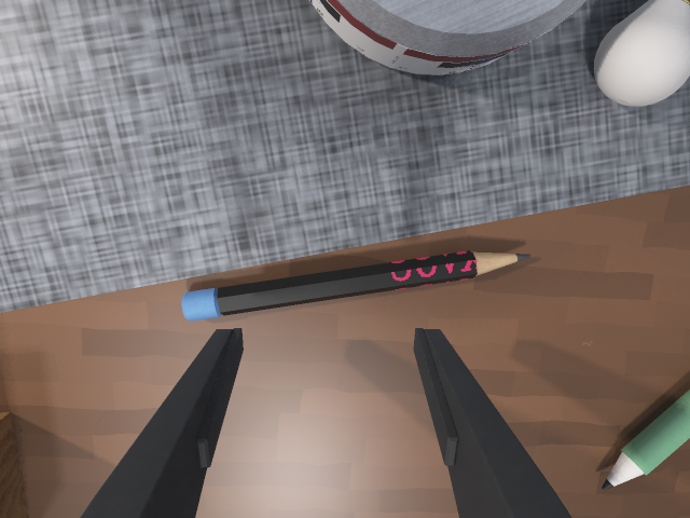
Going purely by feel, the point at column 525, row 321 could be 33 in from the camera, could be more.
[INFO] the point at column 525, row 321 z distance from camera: 7 in.
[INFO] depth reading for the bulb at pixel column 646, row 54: 5 in.
